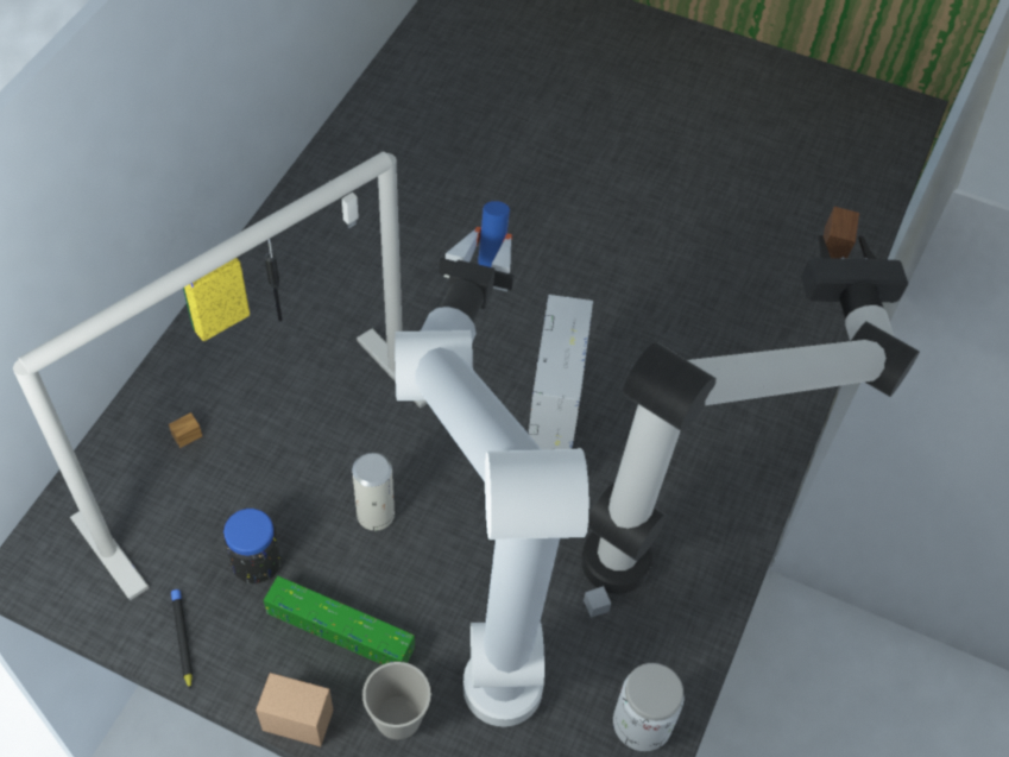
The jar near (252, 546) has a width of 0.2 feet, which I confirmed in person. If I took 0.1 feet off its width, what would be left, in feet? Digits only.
0.1
